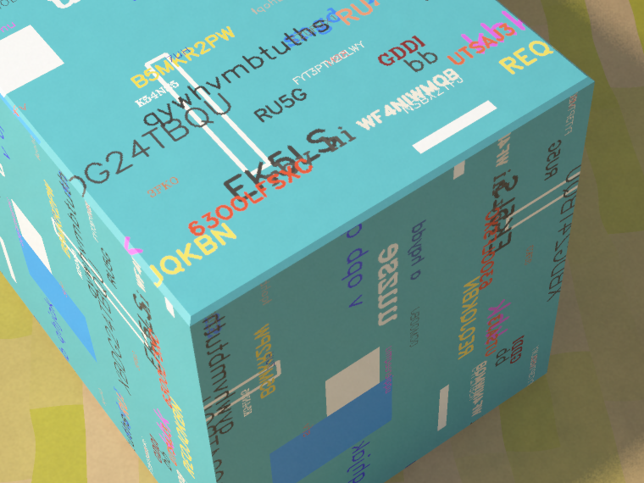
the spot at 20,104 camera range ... 22 cm.
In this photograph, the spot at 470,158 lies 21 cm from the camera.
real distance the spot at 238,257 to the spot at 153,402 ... 5 cm.
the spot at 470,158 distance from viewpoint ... 21 cm.
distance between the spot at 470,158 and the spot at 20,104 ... 6 cm.
